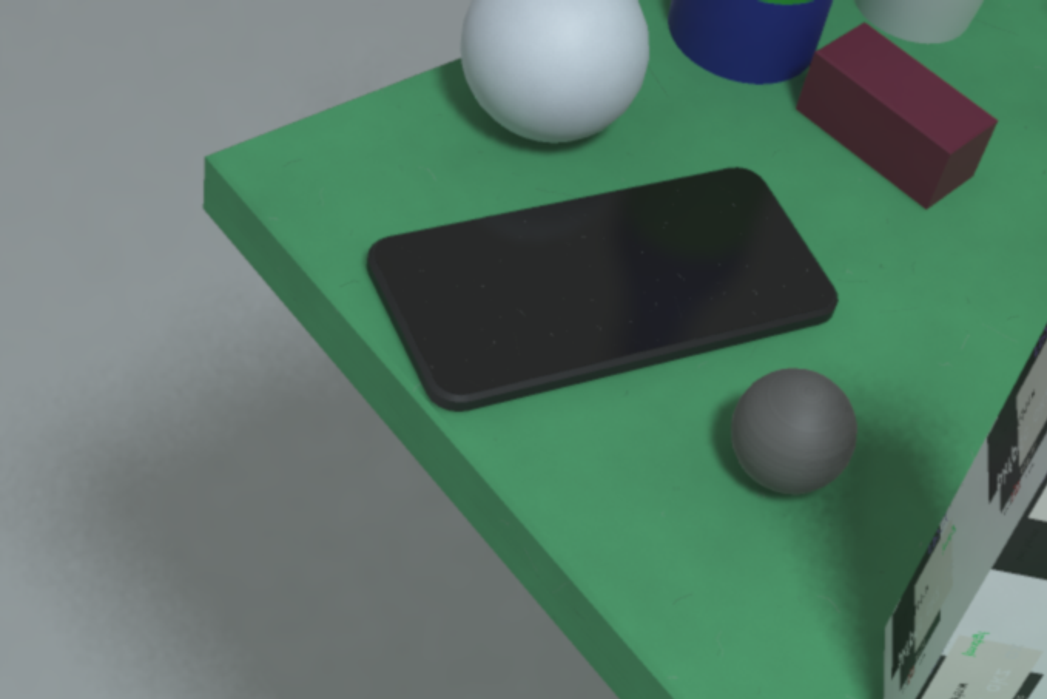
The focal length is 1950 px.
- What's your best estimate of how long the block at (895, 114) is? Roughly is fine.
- 0.07 metres.
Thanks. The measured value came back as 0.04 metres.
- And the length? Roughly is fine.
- 0.04 metres.
